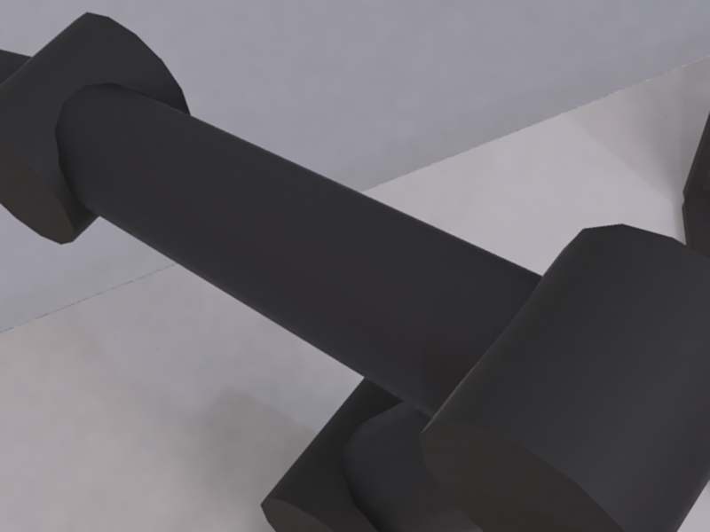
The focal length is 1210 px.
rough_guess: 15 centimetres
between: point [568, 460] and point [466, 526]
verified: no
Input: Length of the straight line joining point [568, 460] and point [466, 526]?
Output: My estimate is 14.3 centimetres.
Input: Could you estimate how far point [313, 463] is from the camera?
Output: The depth is 58.8 centimetres.
